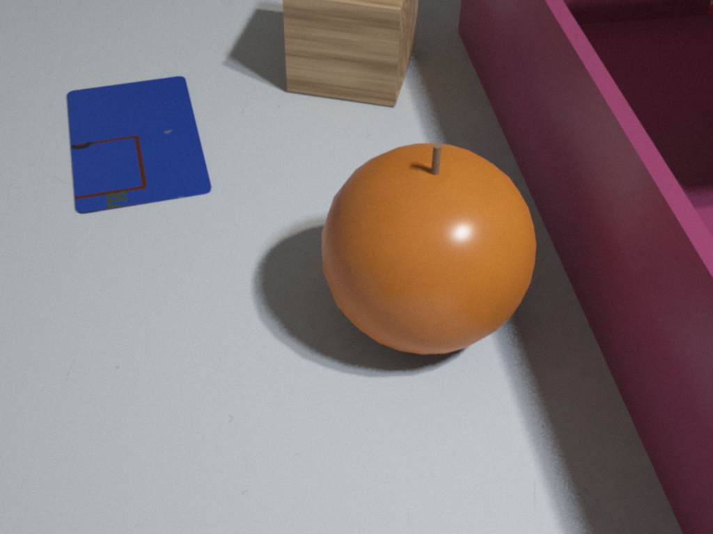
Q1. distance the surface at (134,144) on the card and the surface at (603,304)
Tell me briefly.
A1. roughly 206 mm

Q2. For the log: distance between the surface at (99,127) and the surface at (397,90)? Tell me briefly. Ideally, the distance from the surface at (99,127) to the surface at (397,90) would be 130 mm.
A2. About 133 mm.

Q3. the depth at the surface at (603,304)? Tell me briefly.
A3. Roughly 300 mm from the viewpoint.

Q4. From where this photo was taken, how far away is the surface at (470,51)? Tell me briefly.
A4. 431 mm.

